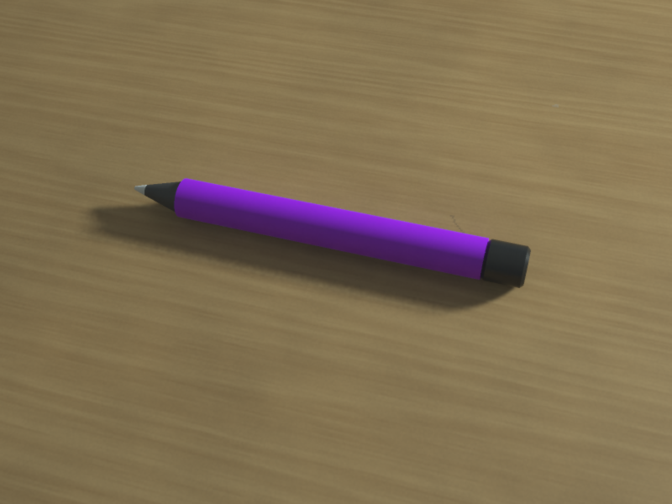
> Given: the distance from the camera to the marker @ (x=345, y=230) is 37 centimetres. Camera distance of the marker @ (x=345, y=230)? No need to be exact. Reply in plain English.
That's given as 37 centimetres.
